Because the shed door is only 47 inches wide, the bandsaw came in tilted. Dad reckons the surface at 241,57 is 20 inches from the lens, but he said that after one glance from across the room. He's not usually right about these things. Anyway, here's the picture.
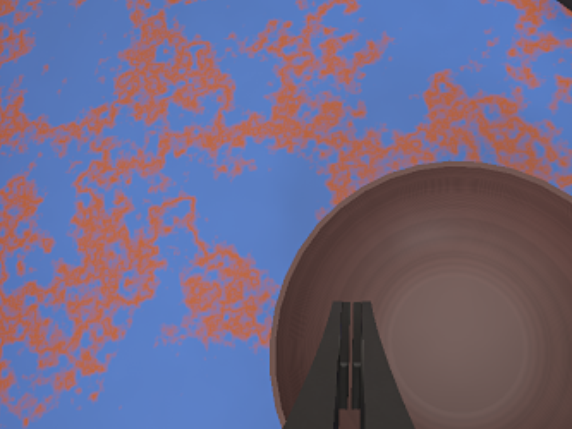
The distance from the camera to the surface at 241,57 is 14.4 inches.
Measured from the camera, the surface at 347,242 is 10.6 inches away.
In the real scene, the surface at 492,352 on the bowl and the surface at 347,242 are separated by 4 inches, point to point.
